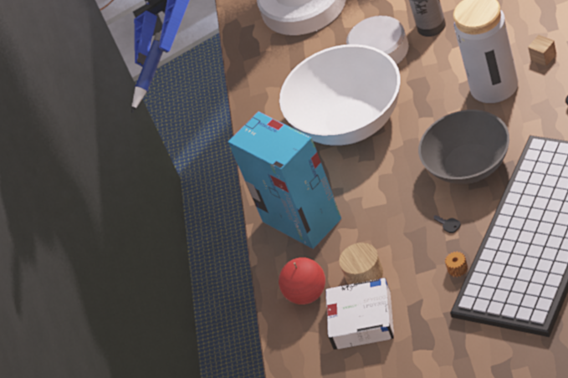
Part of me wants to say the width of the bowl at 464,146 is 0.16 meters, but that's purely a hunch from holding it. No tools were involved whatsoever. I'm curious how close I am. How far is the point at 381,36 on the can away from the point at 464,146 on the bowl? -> Straight line: 0.24 meters.
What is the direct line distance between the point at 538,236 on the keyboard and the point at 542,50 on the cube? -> About 0.32 meters.
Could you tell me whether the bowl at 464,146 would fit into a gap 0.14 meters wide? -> Yes.
